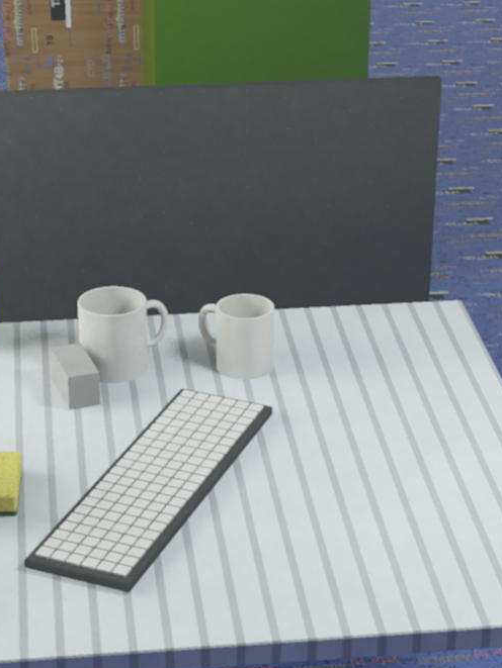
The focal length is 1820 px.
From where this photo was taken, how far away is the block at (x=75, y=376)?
I'd estimate 8ft.
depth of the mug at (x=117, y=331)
Depth: 8ft.
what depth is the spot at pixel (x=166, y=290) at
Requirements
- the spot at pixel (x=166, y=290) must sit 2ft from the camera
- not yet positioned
Estimated at 9ft.
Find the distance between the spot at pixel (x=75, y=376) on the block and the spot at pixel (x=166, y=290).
approx 2ft
